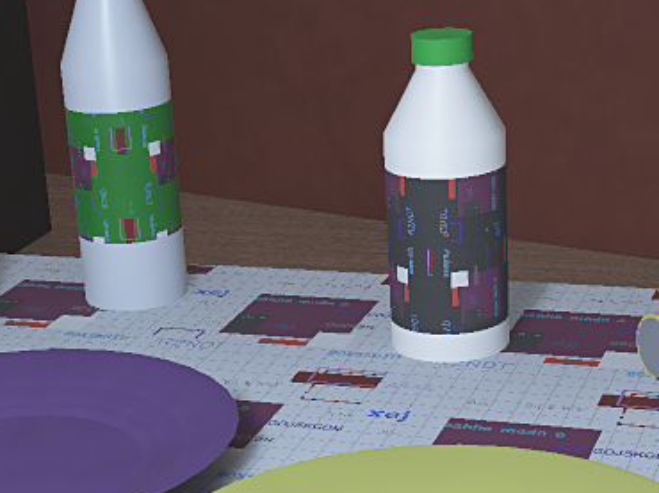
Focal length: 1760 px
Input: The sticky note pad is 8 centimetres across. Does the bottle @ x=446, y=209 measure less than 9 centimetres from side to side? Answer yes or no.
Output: yes
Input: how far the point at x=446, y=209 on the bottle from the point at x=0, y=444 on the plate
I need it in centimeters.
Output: around 25 centimetres
